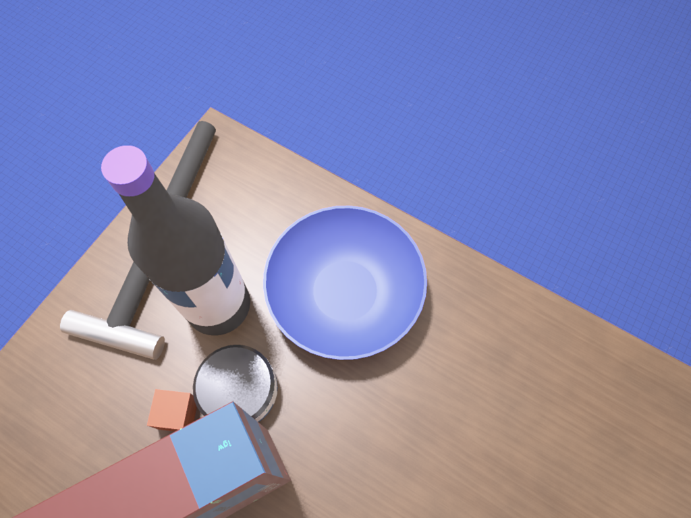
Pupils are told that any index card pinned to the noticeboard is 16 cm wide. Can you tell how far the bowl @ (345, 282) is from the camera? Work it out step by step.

Actual span ≈ 17.9 cm
Endpoints: (263, 282), (426, 282)
Span in pixels = 426 − 263 = 163 px
Focal length ≈ 580 px
Distance from the camera = focal length × actual span / span in pixels = 580 × 17.9 / 163 = 63.7 cm
